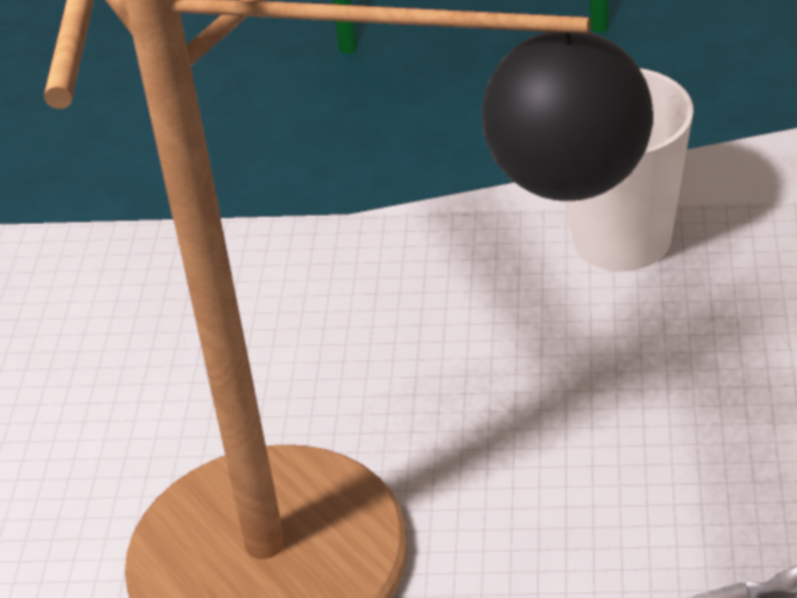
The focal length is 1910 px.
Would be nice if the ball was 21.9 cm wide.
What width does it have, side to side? approx. 6.5 cm
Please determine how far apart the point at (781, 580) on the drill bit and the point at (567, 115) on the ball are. approx. 33.6 cm
